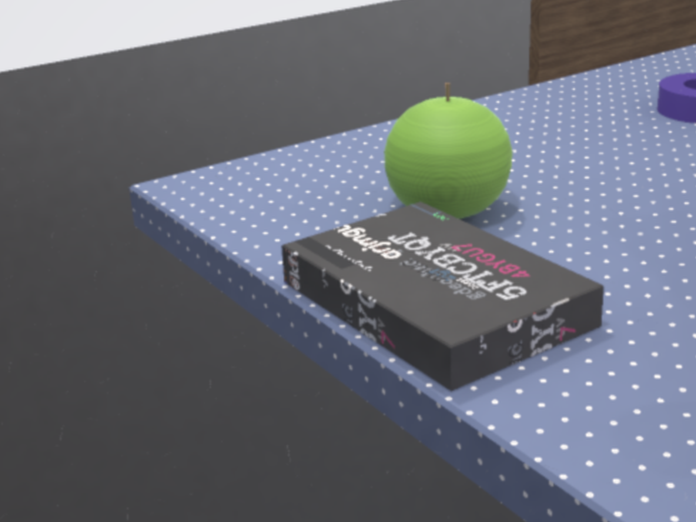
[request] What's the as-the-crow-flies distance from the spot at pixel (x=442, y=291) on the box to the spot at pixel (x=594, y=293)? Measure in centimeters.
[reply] 6.6 centimetres
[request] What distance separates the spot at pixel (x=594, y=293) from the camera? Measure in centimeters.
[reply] 46.3 centimetres
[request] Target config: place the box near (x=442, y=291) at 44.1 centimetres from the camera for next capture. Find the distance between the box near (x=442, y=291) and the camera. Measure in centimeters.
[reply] 46.6 centimetres
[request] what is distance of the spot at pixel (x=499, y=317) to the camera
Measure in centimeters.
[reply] 44.2 centimetres
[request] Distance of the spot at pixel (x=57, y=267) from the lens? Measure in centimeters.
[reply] 276.9 centimetres
